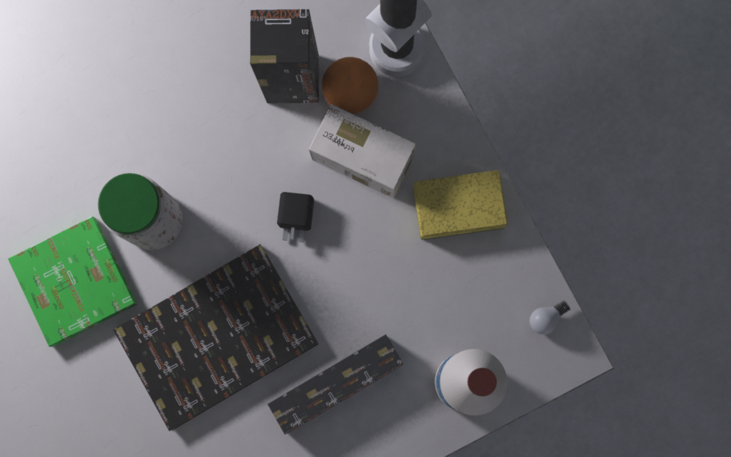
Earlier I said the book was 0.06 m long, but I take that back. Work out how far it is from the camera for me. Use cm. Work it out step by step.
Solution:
Actual size ~ 22.4 cm
Endpoints: (141, 380), (289, 294)
Size in the image = sqrt((289 - 141)**2 + (380 - 294)**2) = 171 px
Focal length ~ 1130 px
Depth = focal length * actual size / size in the image = 1130 * 22.4 / 171 = 148.0 cm
